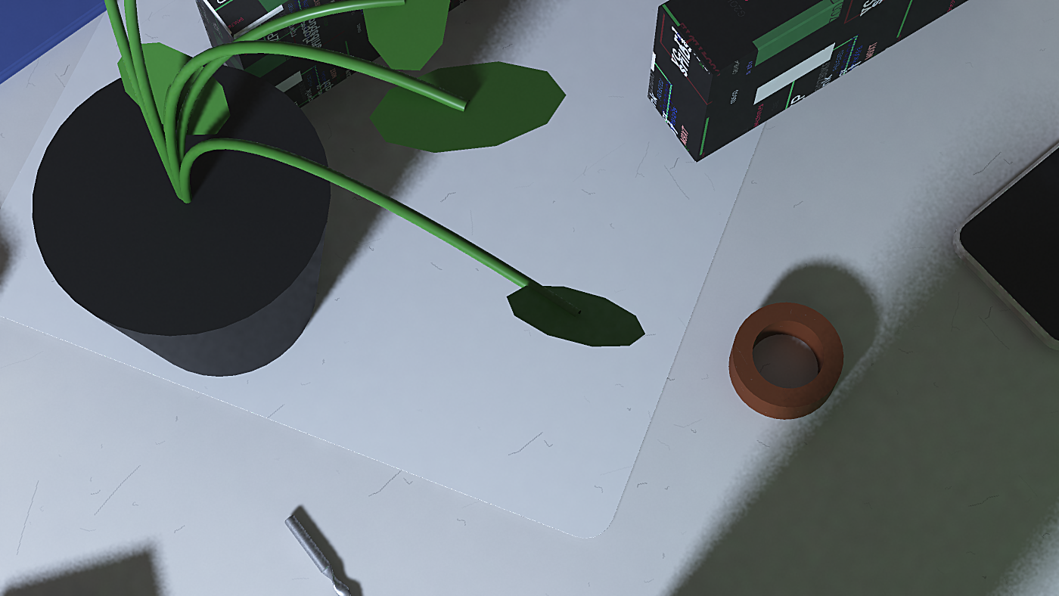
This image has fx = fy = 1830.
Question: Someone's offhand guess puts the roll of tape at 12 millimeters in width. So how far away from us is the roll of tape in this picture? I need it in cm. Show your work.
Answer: Actual size ≈ 4.9 cm
Edge pixels: (736, 336), (834, 385)
Size in the image = sqrt((834 - 736)^2 + (385 - 336)^2) = 110 px
Distance = focal length * actual size / size in the image = 1830 * 4.9 / 110 = 81.5 cm
